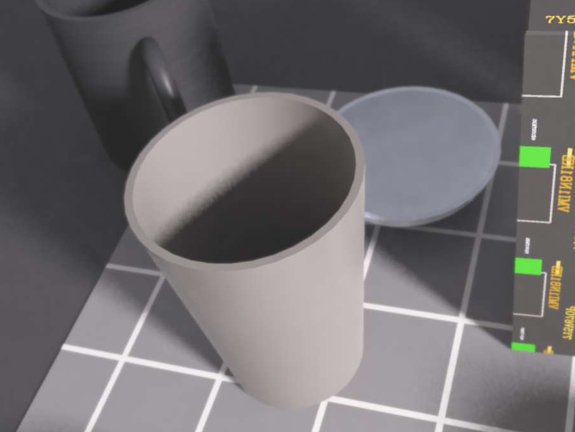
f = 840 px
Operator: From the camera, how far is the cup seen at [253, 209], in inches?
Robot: 13.9
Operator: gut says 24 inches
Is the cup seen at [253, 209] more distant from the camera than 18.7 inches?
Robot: No.
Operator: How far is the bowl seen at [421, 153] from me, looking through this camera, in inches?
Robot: 17.1
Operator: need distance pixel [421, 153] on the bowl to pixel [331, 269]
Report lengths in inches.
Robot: 6.6
